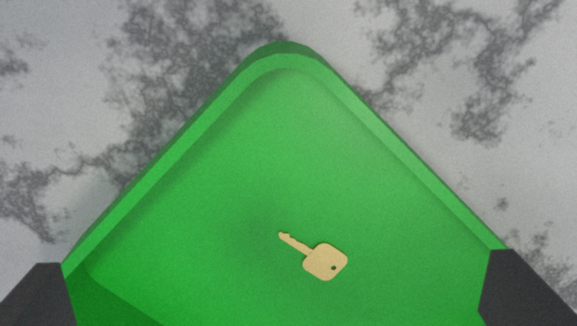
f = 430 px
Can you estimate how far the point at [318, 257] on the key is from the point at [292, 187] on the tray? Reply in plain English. The straight-line distance between the point at [292, 187] on the tray and the point at [318, 257] on the key is 0.057m.
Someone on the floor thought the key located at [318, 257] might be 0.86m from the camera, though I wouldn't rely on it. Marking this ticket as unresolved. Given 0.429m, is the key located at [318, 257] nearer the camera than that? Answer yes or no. yes
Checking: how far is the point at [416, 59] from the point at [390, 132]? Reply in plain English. Taking depth into account, the point at [416, 59] and the point at [390, 132] are 0.06m apart.
